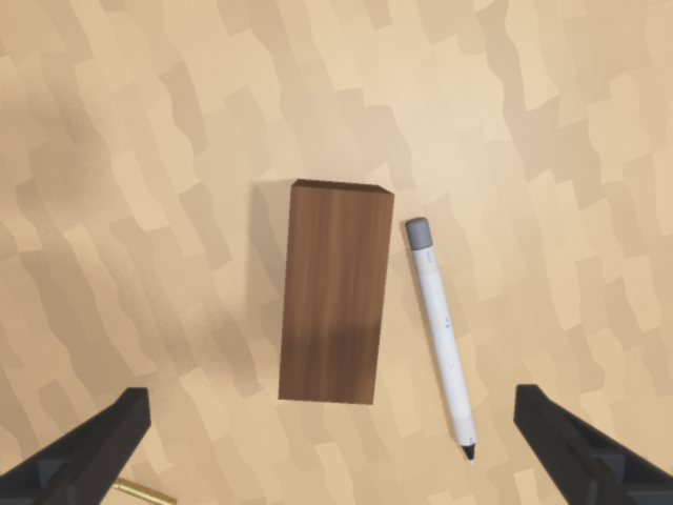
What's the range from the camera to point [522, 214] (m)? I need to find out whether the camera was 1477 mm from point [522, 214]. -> 0.236
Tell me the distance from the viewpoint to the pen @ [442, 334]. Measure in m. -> 0.235
